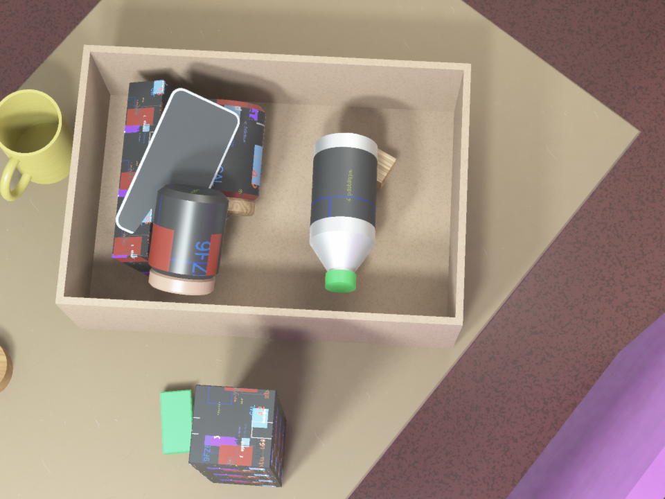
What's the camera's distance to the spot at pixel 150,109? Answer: 131 cm
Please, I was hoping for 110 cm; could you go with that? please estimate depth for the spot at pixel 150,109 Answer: 131 cm
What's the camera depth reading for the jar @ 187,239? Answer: 122 cm
